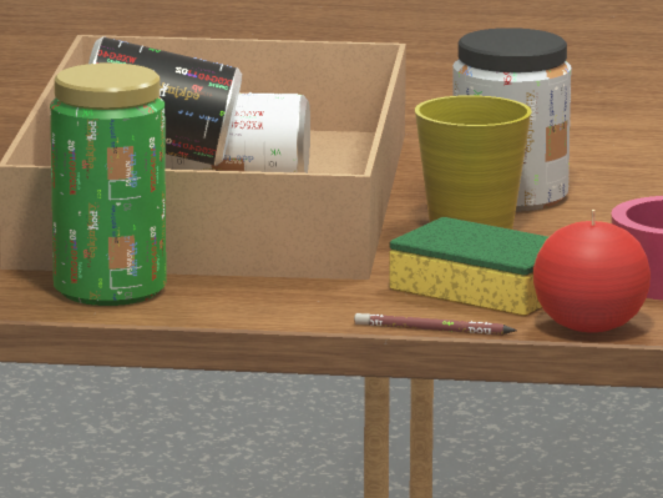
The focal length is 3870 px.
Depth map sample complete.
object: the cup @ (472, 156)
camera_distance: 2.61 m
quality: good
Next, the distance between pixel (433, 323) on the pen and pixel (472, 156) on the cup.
I get 0.19 m.
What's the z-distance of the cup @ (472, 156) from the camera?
Using the given value, 2.61 m.
